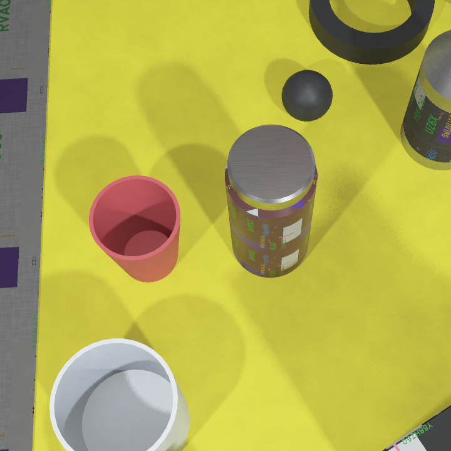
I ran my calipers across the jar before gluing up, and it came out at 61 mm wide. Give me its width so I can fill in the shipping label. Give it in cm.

6.1 centimetres

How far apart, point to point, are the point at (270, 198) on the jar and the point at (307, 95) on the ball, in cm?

~19.3 centimetres

